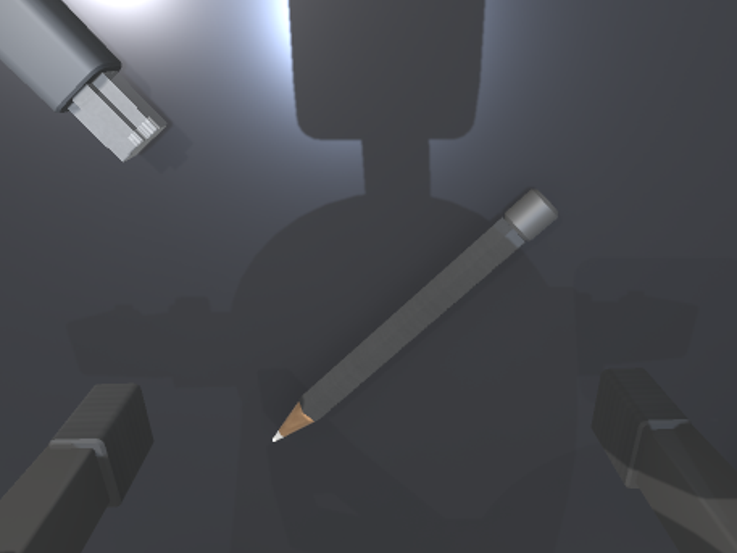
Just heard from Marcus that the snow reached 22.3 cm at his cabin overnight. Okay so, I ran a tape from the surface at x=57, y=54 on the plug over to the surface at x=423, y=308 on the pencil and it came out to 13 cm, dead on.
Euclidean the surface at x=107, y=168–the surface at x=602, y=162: 16.3 cm
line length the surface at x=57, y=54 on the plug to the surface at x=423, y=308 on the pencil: 13 cm
